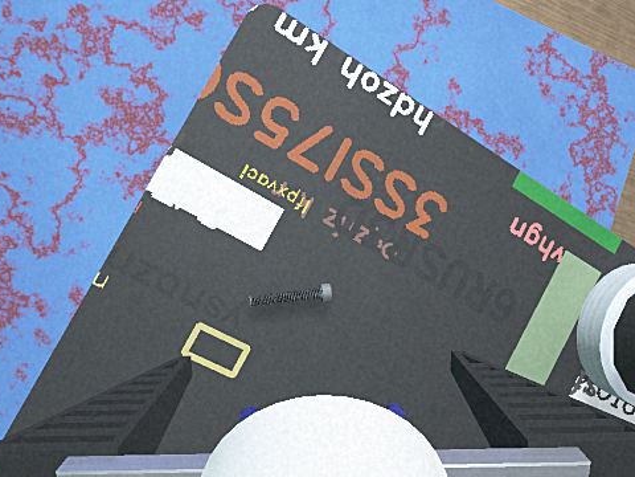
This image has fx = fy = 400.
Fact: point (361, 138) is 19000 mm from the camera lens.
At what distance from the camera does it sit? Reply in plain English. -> 19000 mm can't be right. It looks like about 221 mm.
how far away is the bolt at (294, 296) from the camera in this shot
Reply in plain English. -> The camera is 212 mm from the bolt at (294, 296).
